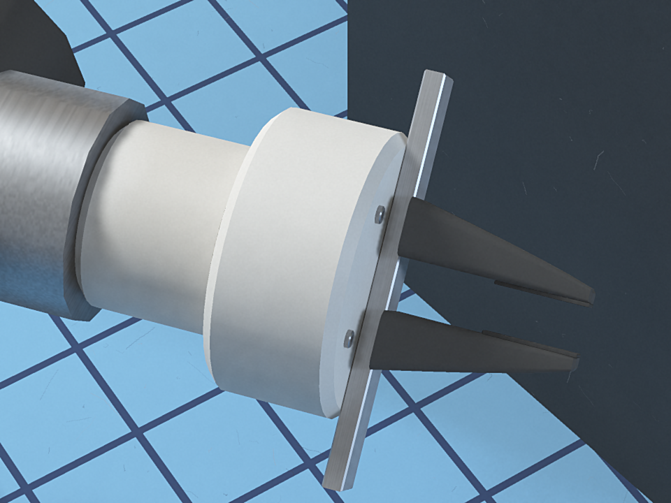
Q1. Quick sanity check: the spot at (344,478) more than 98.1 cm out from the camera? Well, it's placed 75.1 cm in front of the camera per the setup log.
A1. no

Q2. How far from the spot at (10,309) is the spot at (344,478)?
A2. 41.7 cm

